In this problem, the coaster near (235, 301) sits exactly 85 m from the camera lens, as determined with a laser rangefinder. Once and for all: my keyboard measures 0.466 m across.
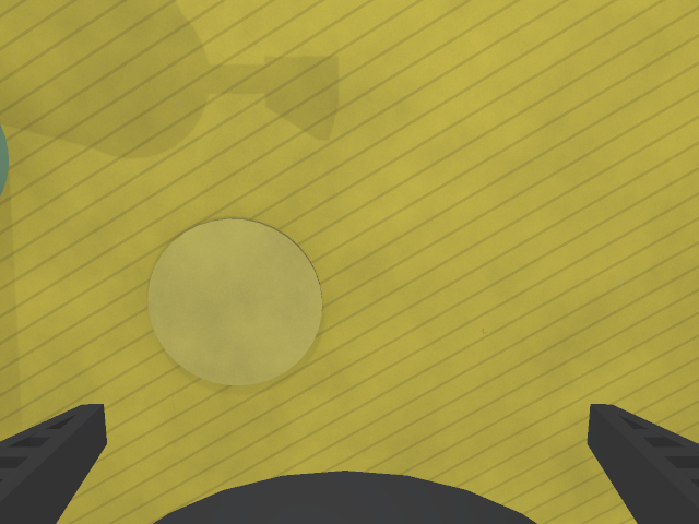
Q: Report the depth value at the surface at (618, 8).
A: 0.324 m
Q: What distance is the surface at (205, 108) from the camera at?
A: 0.331 m
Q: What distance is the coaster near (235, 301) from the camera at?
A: 85 m can't be right. It looks like about 0.351 m.
